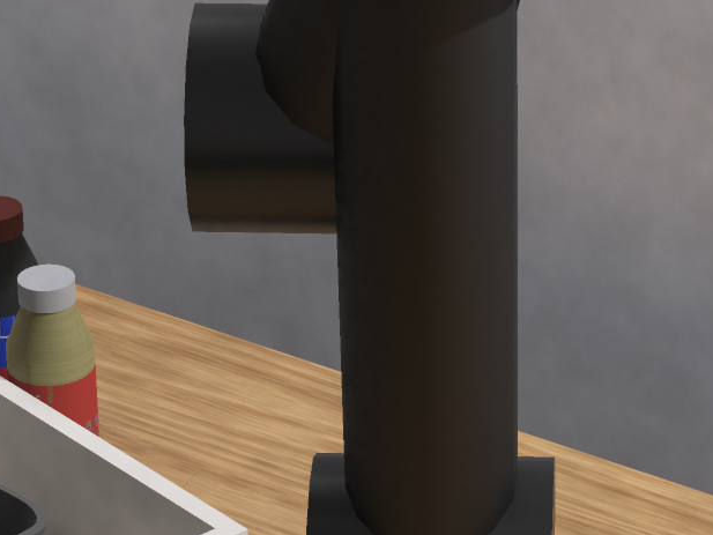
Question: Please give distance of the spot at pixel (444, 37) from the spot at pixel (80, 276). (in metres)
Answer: Approximately 0.99 m.

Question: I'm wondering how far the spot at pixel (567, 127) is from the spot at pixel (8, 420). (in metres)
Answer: Approximately 0.4 m.

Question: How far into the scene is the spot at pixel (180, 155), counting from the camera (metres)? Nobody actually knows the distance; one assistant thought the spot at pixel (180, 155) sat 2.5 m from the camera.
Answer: Approximately 2.51 m.

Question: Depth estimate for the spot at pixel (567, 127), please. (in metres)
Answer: Approximately 2.32 m.

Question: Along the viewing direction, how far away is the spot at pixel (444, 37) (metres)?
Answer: Approximately 1.64 m.

